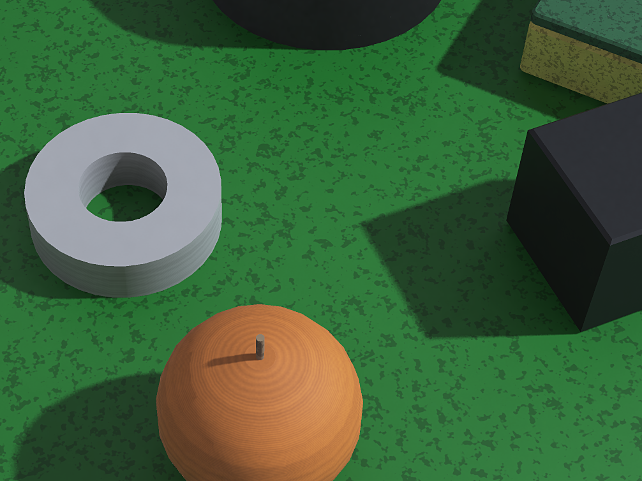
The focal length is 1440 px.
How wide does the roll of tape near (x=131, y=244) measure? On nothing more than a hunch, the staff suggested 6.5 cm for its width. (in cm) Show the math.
Distance from the camera ≈ 51.1 cm
Opposite edges: (28, 218), (220, 192)
Apparent span = √((220 − 28)² + (218 − 192)²) = 194 px
True span = distance from the camera × apparent span ÷ focal length = 51.1 × 194 ÷ 1440 = 6.9 cm
